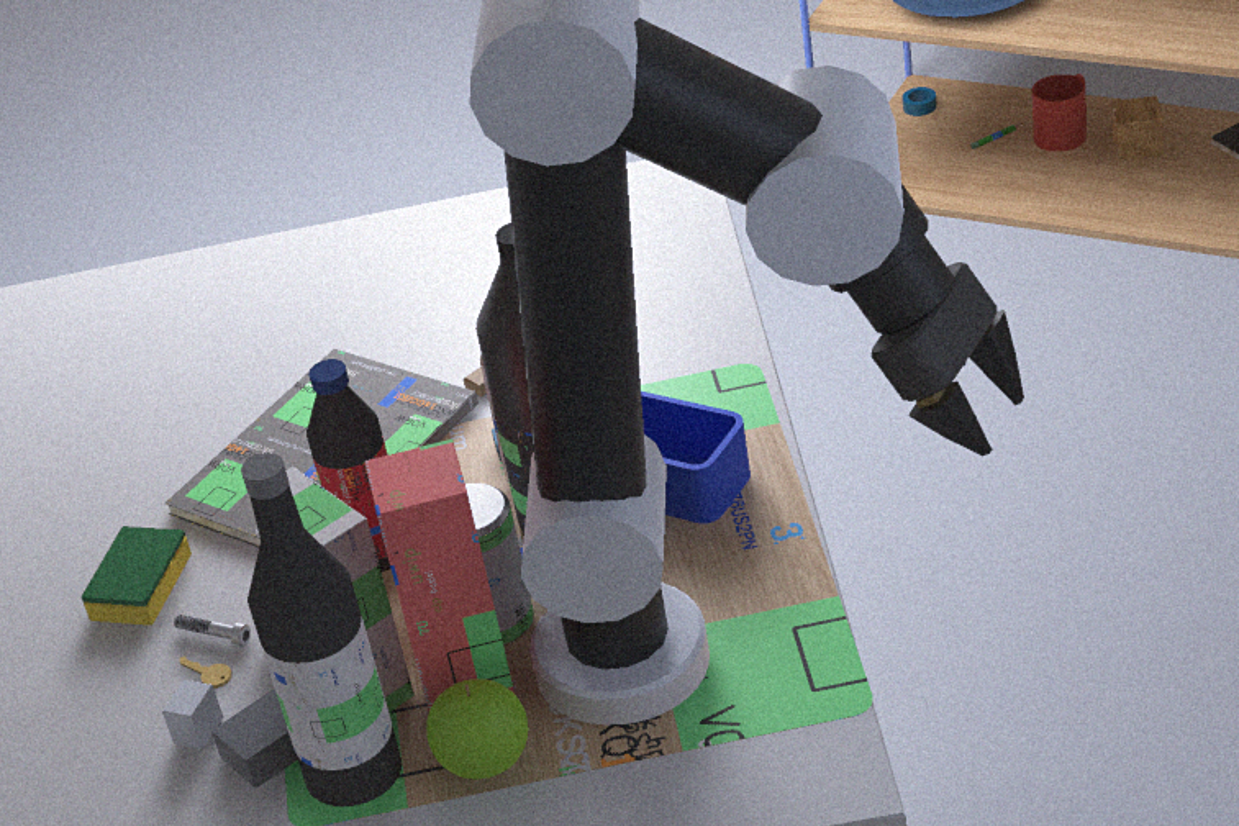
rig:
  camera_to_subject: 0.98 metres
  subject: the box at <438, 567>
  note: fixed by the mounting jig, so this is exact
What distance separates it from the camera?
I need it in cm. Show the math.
Depth = 98.0 cm (as stated)
There's nothing to calculate: the depth is 98.0 cm.
